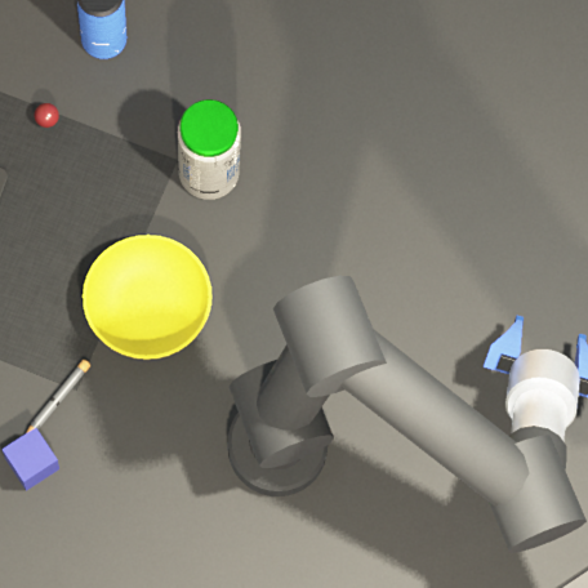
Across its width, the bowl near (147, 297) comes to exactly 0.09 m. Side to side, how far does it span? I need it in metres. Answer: 0.09 m wide.
